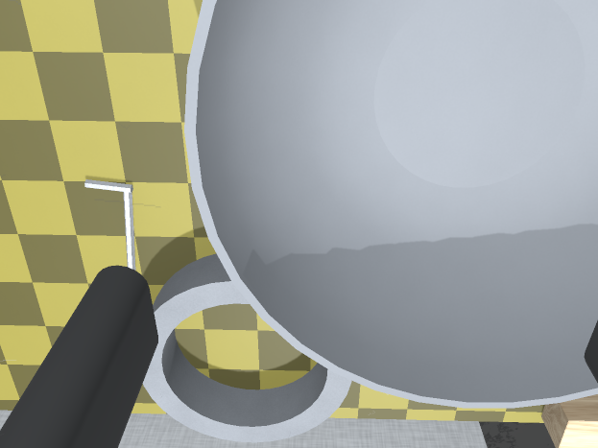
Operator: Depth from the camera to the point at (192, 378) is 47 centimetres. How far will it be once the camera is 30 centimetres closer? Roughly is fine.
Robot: That comes to 17 centimetres.
